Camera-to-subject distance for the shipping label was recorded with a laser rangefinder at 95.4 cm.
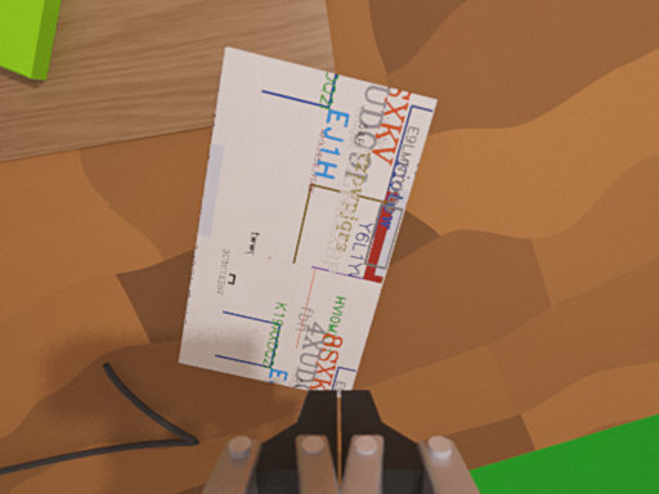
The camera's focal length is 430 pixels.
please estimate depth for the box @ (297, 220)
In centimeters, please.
23.2 cm
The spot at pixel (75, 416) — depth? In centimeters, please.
30.3 cm
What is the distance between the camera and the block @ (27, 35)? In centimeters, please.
21.3 cm
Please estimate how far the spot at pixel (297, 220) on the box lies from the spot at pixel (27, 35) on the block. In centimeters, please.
16.4 cm
